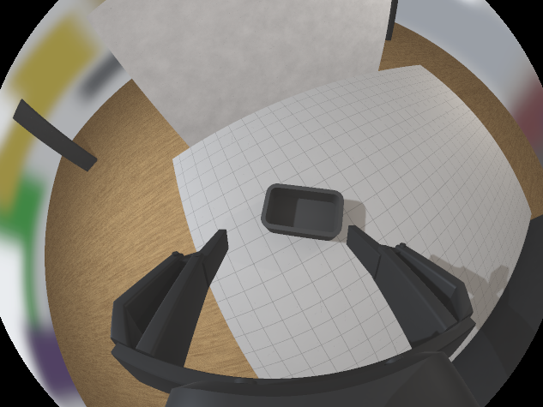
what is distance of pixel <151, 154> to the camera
roughly 1361 mm
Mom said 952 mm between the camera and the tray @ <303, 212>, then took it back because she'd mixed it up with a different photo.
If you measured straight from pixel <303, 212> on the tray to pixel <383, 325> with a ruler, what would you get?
roughly 254 mm
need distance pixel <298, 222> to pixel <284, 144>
roughly 170 mm
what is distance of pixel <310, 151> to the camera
roughly 356 mm
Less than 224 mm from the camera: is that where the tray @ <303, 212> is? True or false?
false
